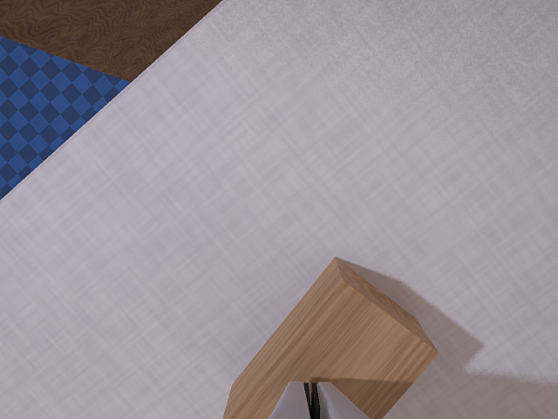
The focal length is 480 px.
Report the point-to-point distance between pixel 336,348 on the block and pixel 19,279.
approx. 0.128 metres

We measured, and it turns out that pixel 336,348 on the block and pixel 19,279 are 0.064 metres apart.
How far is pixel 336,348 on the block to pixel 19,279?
0.064 metres

